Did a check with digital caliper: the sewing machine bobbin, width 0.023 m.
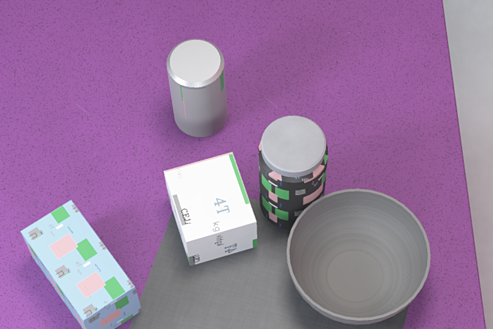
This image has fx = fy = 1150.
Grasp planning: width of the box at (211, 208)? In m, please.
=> Around 0.08 m, I'd say.
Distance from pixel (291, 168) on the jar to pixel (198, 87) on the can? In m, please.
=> roughly 0.16 m
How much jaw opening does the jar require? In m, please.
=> Around 0.07 m across.
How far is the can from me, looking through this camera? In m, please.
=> Somewhere near 1.3 m.
